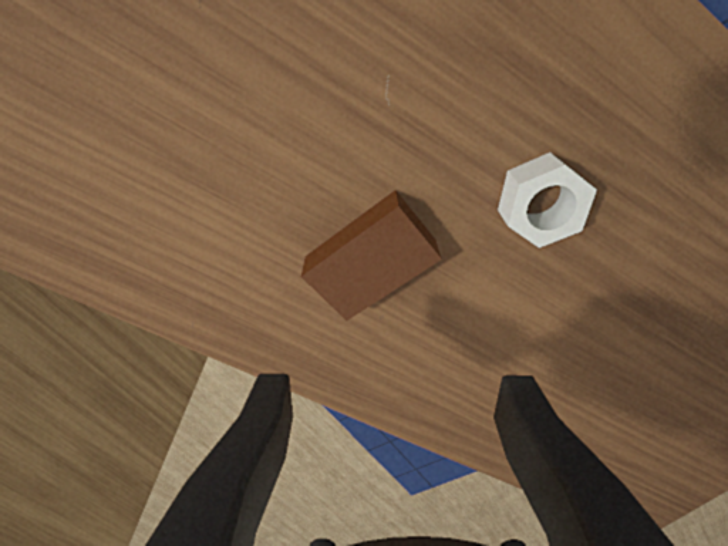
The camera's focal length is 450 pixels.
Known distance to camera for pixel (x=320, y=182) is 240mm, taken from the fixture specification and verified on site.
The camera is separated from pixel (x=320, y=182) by 240mm.
